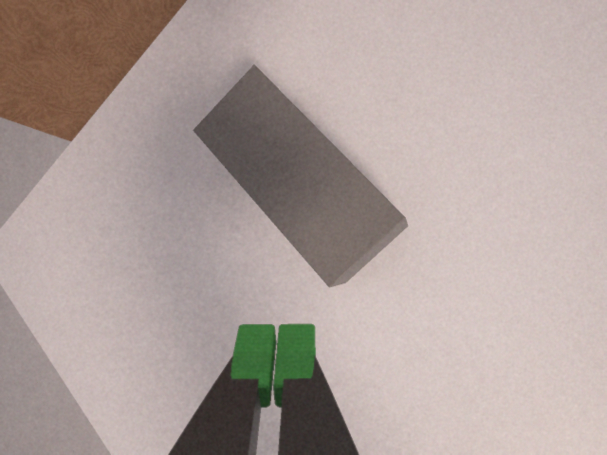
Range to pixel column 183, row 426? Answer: around 30.1 centimeters
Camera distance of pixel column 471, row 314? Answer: around 25.2 centimeters
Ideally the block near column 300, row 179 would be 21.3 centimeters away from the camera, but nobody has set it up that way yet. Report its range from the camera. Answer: around 23.4 centimeters
